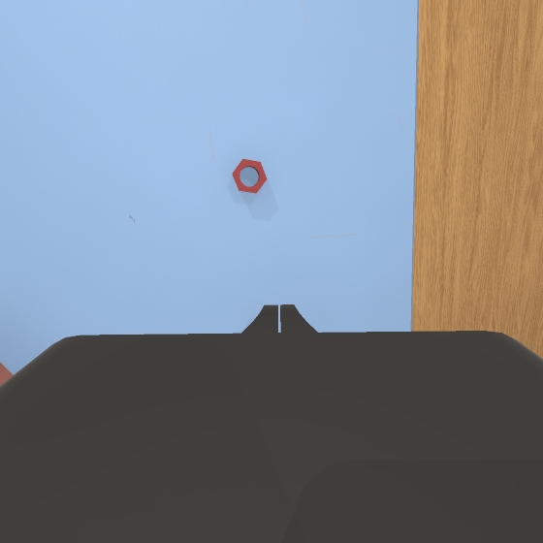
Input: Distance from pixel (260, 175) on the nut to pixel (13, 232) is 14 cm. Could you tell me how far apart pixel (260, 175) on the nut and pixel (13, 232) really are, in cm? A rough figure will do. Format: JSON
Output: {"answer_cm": 14}
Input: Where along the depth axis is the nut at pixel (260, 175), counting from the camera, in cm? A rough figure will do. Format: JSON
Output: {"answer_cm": 16}
